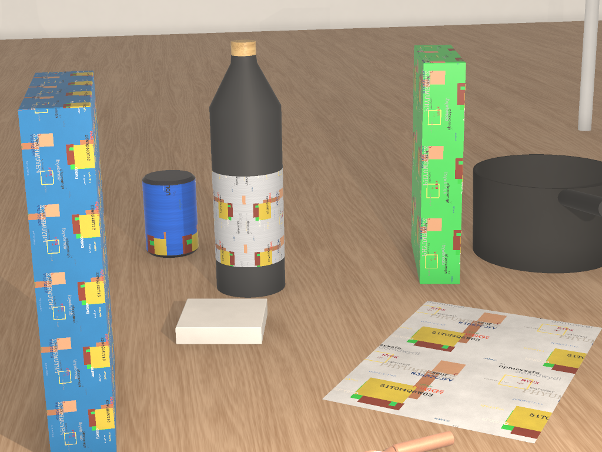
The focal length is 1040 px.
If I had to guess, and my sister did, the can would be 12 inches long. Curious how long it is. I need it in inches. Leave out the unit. 5
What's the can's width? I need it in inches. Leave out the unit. 3
